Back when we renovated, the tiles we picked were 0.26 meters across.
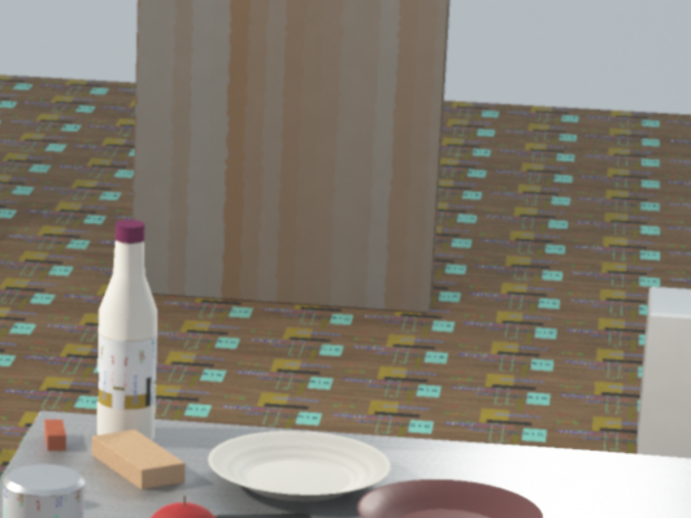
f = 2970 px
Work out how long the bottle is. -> approx. 0.22 meters
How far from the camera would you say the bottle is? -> approx. 3.05 meters
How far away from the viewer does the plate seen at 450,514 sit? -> approx. 2.91 meters
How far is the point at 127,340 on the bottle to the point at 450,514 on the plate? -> approx. 0.39 meters
